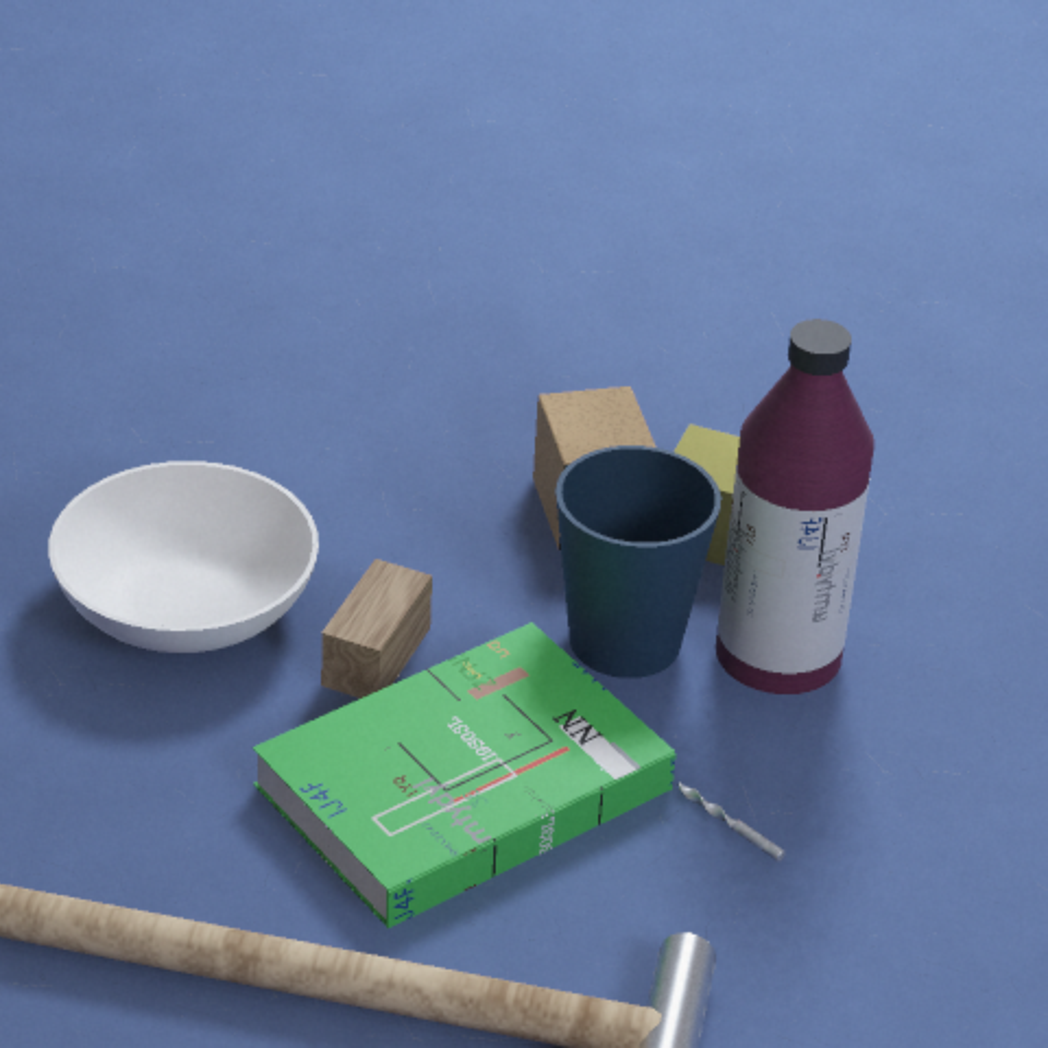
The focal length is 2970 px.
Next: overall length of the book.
Roughly 0.18 m
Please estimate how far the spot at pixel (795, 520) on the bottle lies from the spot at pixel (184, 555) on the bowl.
Roughly 0.35 m
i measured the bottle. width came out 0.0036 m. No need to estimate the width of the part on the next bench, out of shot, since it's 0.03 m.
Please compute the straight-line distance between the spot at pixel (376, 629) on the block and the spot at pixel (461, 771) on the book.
Roughly 0.1 m
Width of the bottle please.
I think there's been a mix-up: it looks like 0.07 m, not 0.0036 m.
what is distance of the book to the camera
Roughly 1.47 m
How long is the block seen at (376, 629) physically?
Roughly 0.08 m
